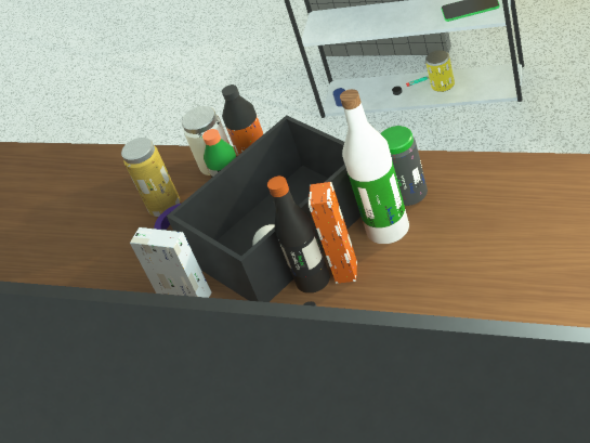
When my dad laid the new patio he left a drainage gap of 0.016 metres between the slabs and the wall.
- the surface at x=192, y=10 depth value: 4.06 metres
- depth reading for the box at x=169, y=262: 1.81 metres
